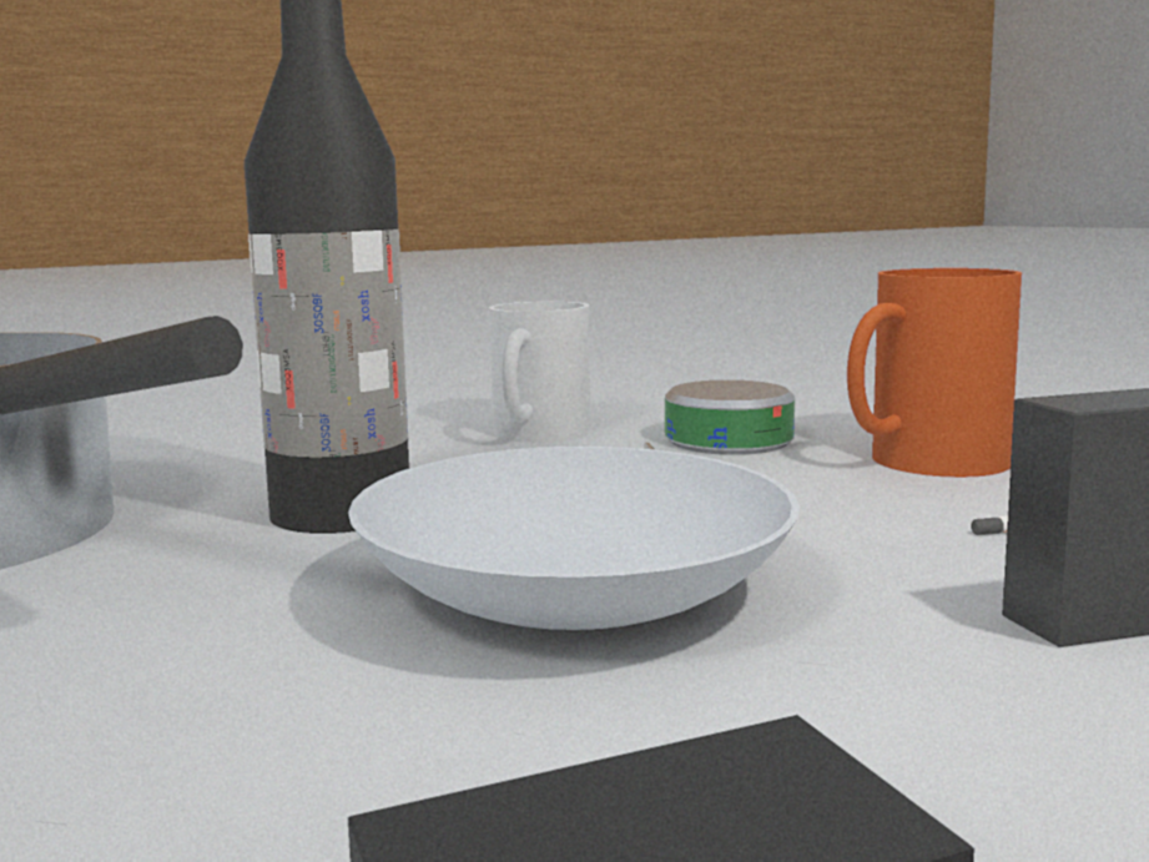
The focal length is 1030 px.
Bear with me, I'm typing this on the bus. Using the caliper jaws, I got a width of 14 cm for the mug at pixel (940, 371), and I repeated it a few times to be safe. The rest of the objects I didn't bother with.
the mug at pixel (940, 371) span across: 14 cm.
